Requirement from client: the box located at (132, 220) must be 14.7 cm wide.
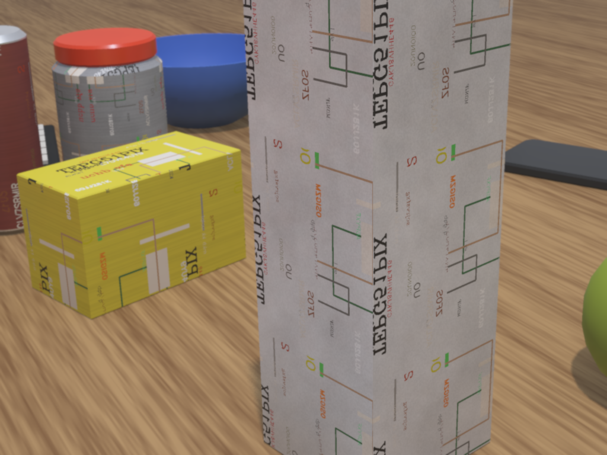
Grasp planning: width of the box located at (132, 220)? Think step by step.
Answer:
Depth ≈ 59.3 cm
Endpoints: (27, 253), (242, 195)
Apparent size = √((242 − 27)² + (253 − 195)²) = 223 px
Focal length ≈ 990 px
True size = depth × apparent size / focal length = 59.3 × 223 / 990 = 13.4 cm
